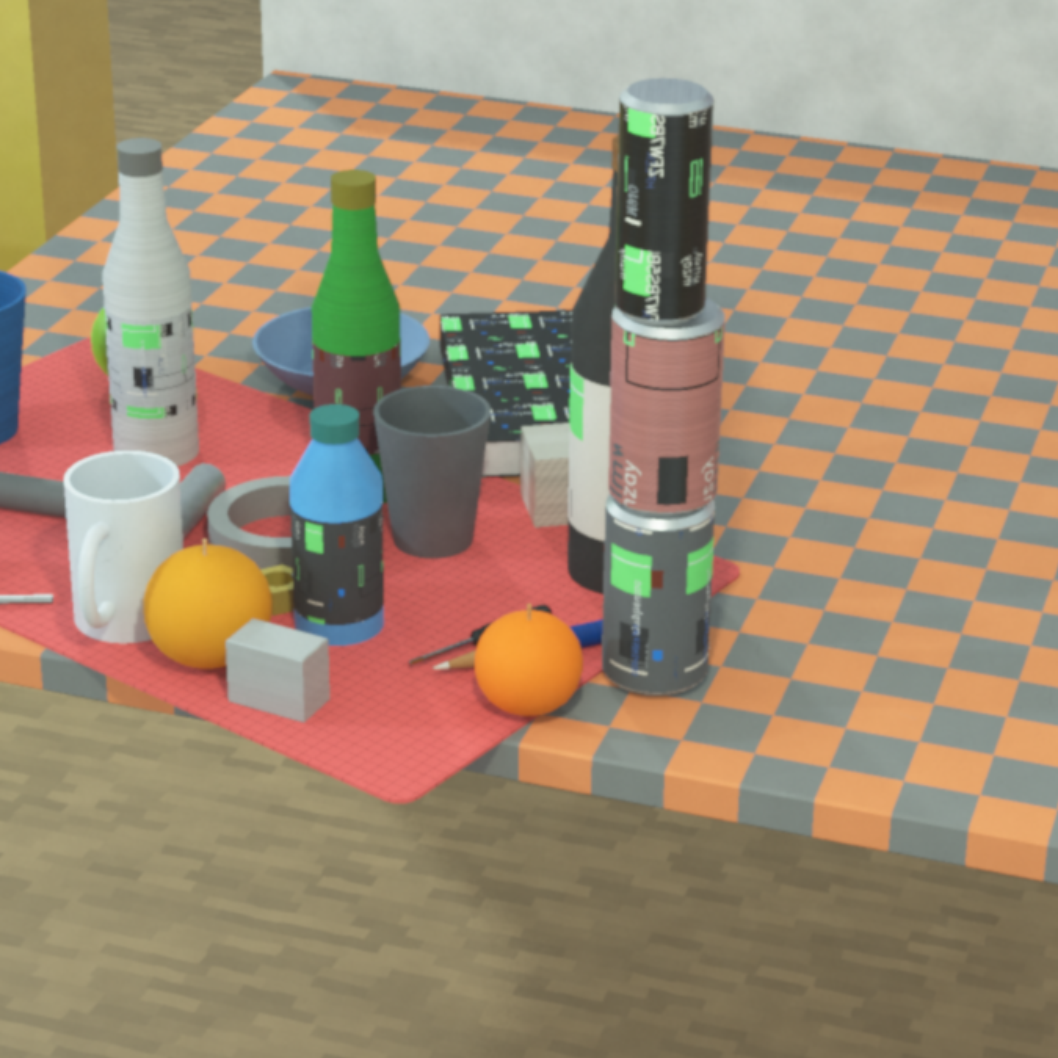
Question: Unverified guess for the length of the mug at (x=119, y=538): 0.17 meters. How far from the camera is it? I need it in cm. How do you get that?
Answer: True size ≈ 12.1 cm
Edge pixels: (120, 451), (130, 641)
Apparent size = sqrt((130 - 120)^2 + (641 - 451)^2) = 190 px
Focal length ≈ 2750 px
Distance = focal length * true size / apparent size = 2750 * 12.1 / 190 = 175.1 cm
